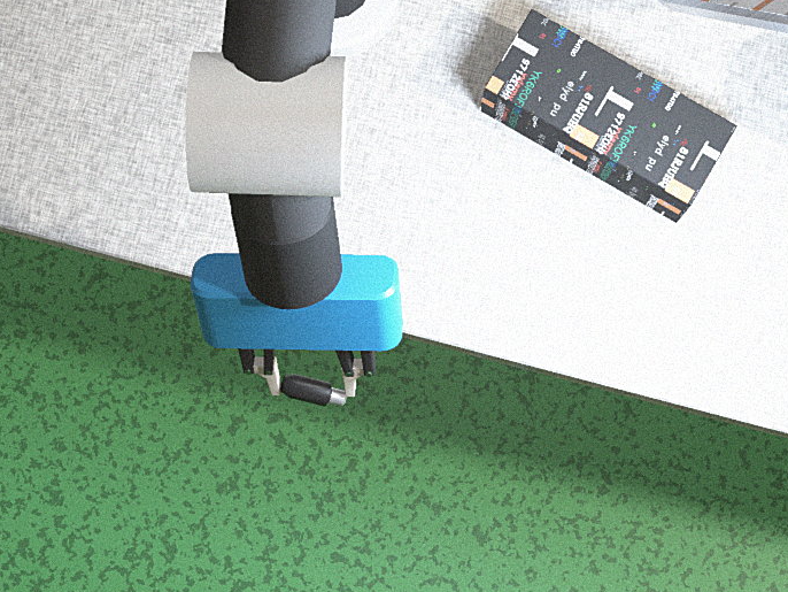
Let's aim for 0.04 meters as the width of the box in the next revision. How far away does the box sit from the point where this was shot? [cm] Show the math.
Actual size ≈ 9.0 cm
Edge pixels: (576, 166), (634, 66)
Size in the image = √((634 - 576)² + (166 - 66)²) = 116 px
Focal length ≈ 1680 px
Depth = focal length × actual size / size in the image = 1680 × 9.0 / 116 = 130.3 cm
